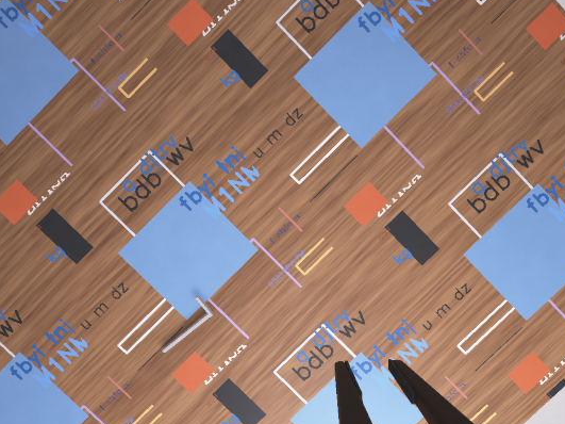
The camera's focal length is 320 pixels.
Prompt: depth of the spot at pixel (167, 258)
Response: 25.7 centimeters

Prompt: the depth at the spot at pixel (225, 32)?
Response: 24.6 centimeters

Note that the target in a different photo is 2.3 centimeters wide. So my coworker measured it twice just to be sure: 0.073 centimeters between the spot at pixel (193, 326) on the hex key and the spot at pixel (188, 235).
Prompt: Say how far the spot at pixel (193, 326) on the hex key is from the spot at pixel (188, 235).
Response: That 0.073 centimeters doesn't fit this picture. I'd estimate 7.4 centimeters.

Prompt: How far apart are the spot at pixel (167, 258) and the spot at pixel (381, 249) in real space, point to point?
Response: 17.6 centimeters

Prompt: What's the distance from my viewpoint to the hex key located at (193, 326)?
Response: 25.8 centimeters

